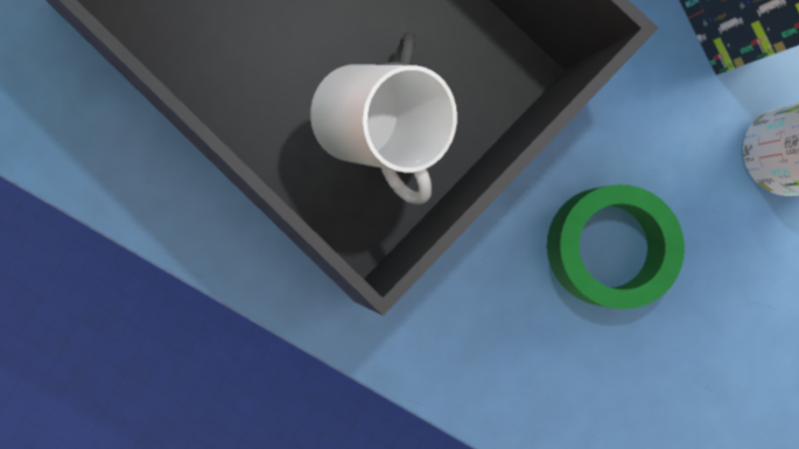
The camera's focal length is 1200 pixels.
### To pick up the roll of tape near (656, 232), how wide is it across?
0.117 meters

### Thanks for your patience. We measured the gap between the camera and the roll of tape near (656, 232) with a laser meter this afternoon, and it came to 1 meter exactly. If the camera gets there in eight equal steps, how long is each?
0.125 meters

